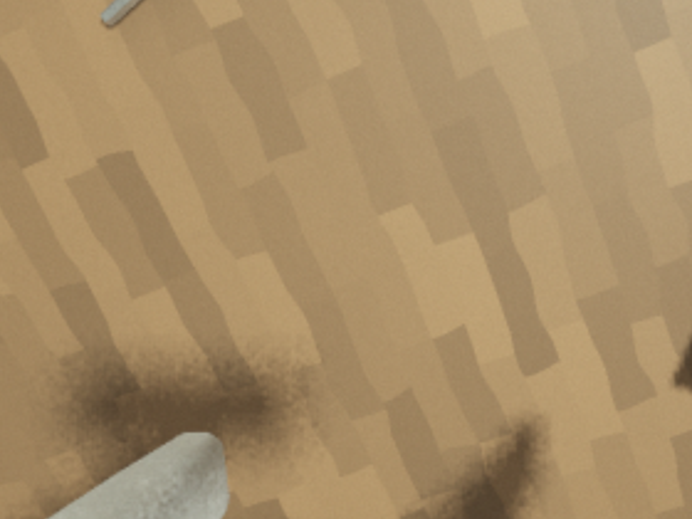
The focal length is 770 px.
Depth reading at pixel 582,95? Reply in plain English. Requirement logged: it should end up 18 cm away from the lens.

Estimated at 24.1 cm.

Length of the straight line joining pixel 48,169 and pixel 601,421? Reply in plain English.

Roughly 20.9 cm.

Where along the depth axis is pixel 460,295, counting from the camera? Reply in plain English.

Roughly 26.3 cm.

